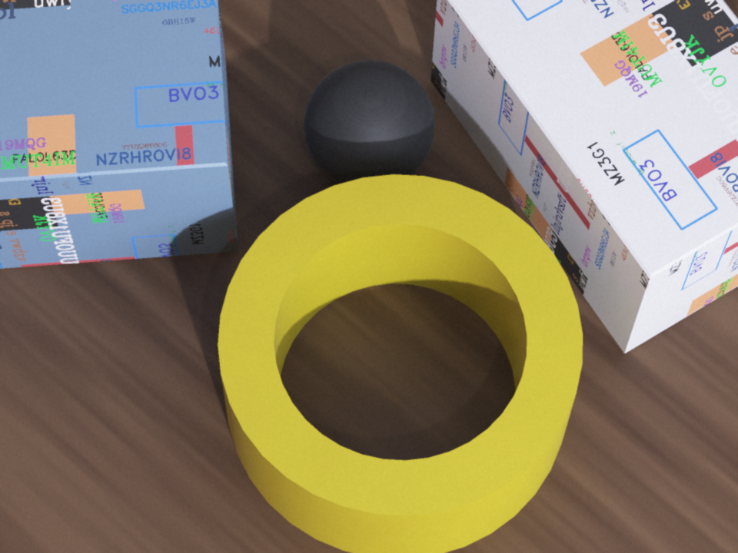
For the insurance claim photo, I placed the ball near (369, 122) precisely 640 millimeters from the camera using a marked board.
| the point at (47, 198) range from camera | 618 millimeters |
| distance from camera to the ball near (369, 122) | 640 millimeters |
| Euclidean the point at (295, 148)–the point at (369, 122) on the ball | 45 millimeters |
